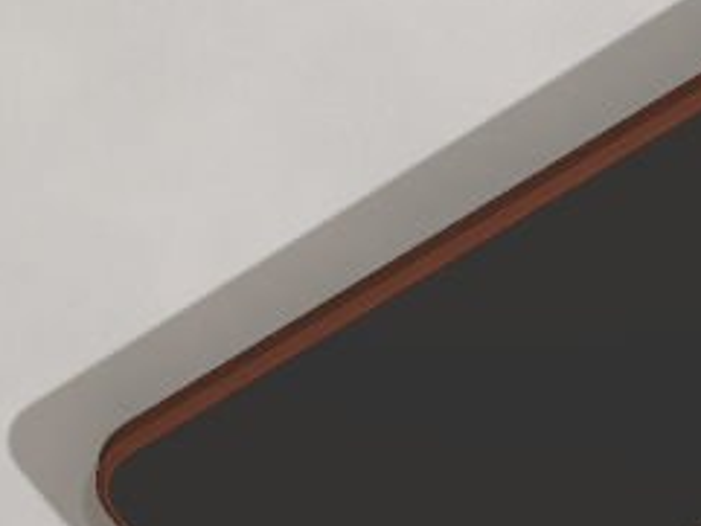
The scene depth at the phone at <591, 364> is 18.9 centimetres.
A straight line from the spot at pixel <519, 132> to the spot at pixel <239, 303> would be 5.1 centimetres long.
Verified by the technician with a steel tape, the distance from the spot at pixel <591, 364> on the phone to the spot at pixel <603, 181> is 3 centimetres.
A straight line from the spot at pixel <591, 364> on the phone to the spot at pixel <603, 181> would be 3 centimetres long.
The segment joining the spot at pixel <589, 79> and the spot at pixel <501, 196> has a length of 2.1 centimetres.
